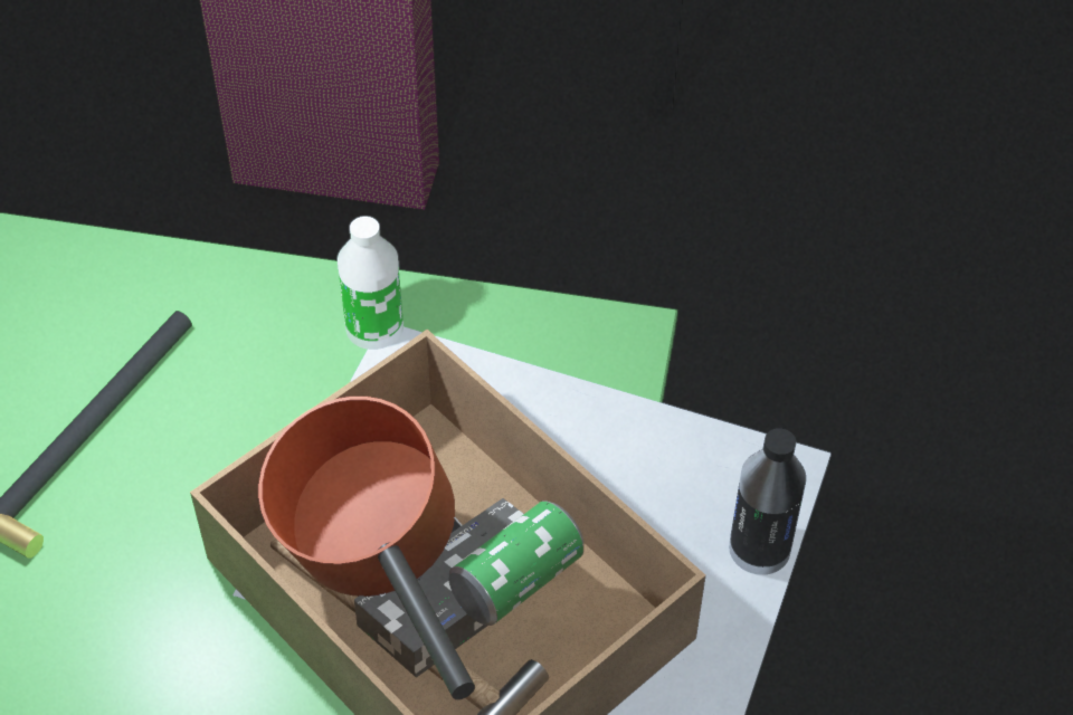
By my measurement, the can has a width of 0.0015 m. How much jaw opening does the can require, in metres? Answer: It looks closer to 0.06 m, so I'd double-check that 0.0015 m.
